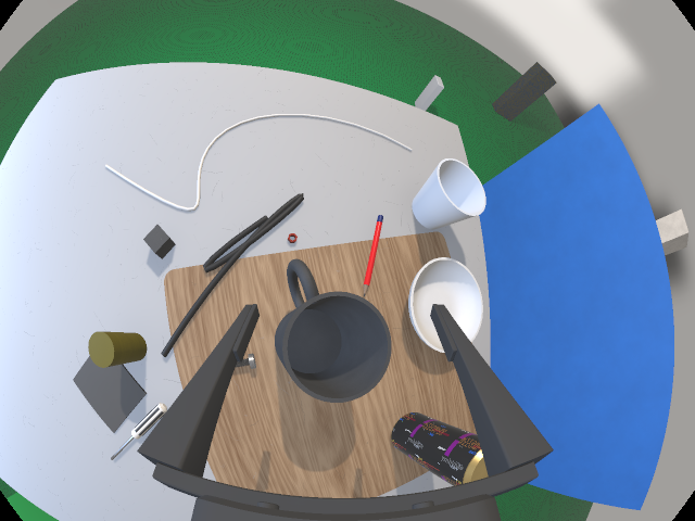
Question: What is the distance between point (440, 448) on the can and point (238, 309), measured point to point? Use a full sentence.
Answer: The Euclidean distance from point (440, 448) on the can to point (238, 309) measures 235 millimetres.

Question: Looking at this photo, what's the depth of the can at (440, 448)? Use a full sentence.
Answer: The can at (440, 448) is at a depth of 178 millimetres.

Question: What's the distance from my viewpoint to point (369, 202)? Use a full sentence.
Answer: The camera is separated from point (369, 202) by 329 millimetres.

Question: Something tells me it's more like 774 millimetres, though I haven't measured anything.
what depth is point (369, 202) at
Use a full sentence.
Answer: Relative to the camera, point (369, 202) sits at a depth of 329 millimetres.

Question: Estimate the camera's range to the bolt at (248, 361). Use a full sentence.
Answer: Measured from the camera, the bolt at (248, 361) is 223 millimetres away.

